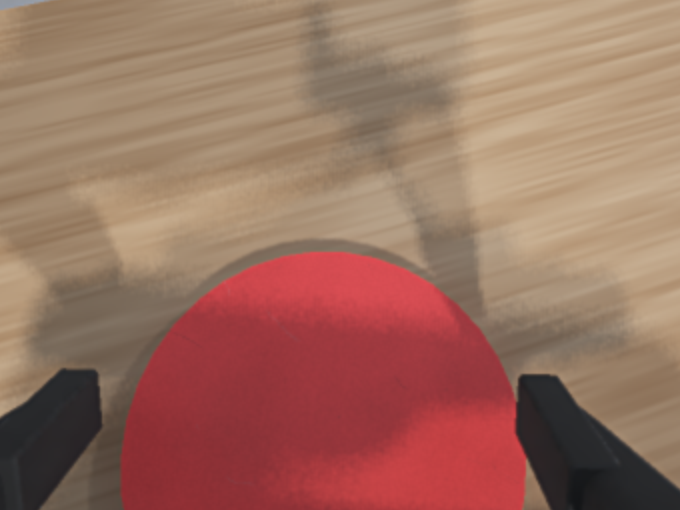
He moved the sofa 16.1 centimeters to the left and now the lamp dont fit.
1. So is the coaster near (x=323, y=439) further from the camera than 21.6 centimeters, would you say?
Nope
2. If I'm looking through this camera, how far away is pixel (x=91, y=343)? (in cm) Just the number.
15.4
